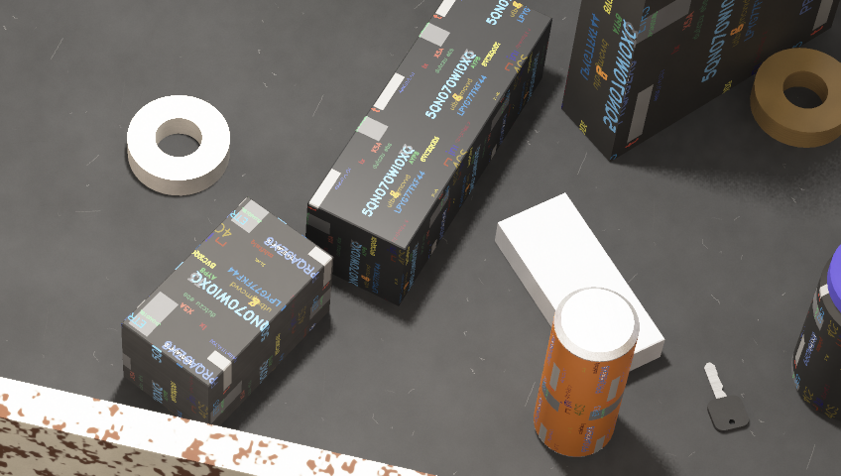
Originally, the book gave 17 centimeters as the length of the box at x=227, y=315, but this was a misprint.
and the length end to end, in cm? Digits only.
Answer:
14
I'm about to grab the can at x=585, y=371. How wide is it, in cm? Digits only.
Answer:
5
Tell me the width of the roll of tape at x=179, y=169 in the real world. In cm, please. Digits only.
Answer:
7
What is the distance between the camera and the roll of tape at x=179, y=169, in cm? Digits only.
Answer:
193
